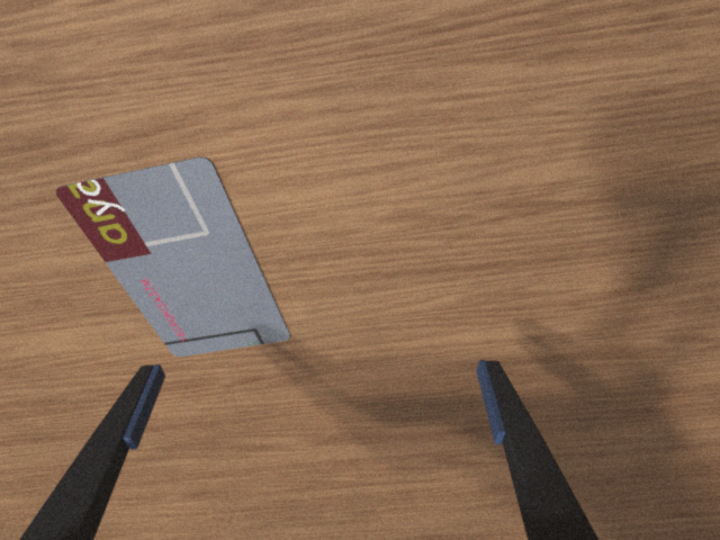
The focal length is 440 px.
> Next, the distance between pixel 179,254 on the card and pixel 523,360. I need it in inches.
About 6 inches
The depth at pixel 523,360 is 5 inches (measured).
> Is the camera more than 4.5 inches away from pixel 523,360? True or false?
True
